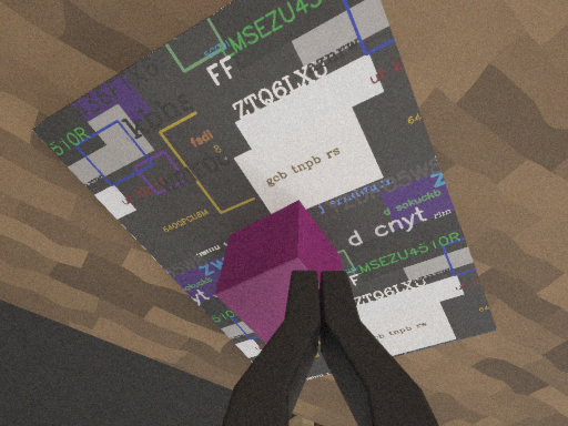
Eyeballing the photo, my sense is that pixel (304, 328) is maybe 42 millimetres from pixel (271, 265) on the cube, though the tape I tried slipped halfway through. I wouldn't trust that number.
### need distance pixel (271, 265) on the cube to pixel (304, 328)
57 millimetres

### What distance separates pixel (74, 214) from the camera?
217 millimetres

